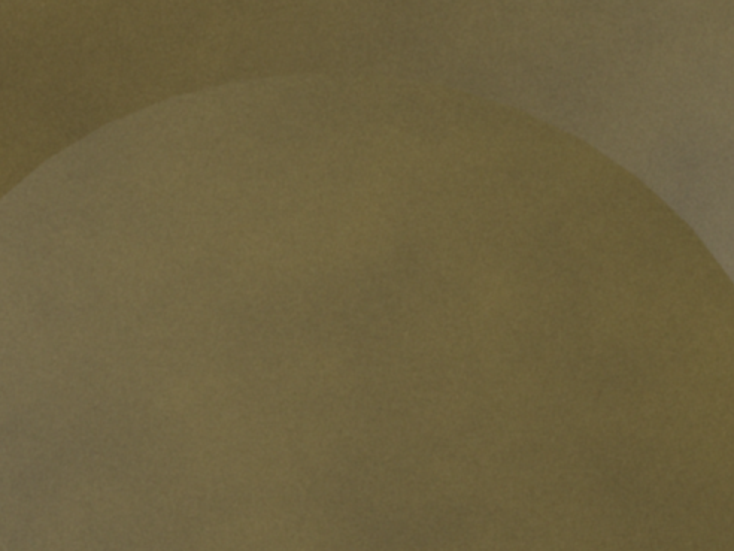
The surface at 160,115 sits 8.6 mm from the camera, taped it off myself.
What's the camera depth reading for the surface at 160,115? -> I think there's been a mix-up: it looks like 484 mm, not 8.6 mm.
